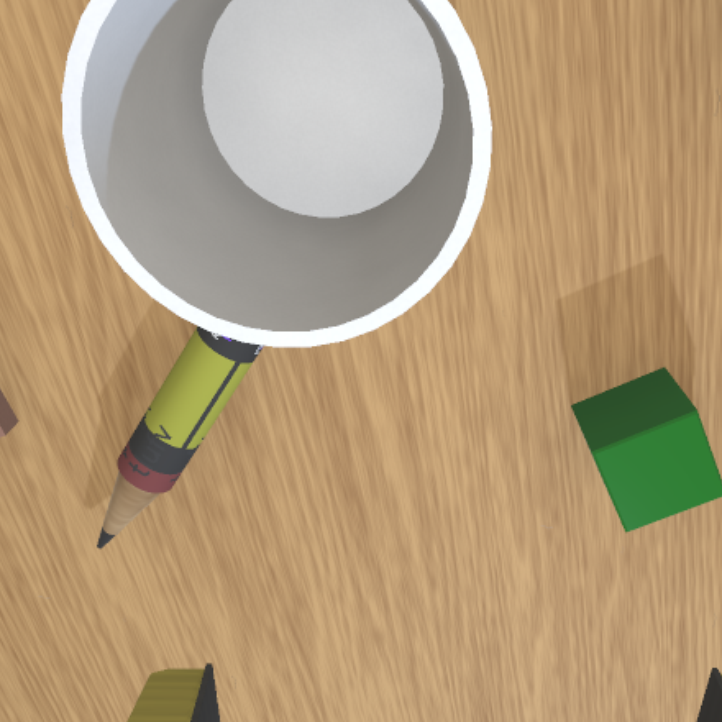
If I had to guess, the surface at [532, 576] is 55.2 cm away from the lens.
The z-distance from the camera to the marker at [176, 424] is 23.3 cm.
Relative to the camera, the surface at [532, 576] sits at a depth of 27.4 cm.
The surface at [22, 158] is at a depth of 22.4 cm.
